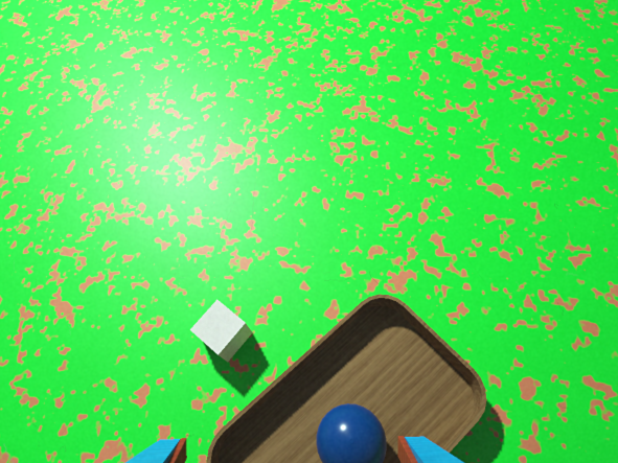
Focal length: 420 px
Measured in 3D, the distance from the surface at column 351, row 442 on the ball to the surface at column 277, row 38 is 14.9 inches.
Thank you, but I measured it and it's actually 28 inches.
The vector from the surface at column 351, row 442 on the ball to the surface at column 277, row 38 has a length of 28 inches.
